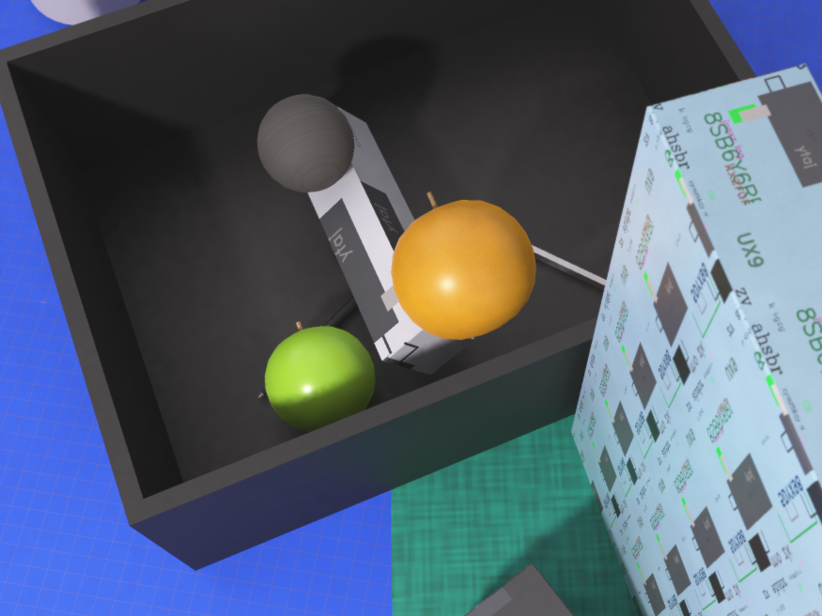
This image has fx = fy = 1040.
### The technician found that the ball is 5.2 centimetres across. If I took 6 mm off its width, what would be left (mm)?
46 mm.

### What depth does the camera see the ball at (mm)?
Around 559 mm.

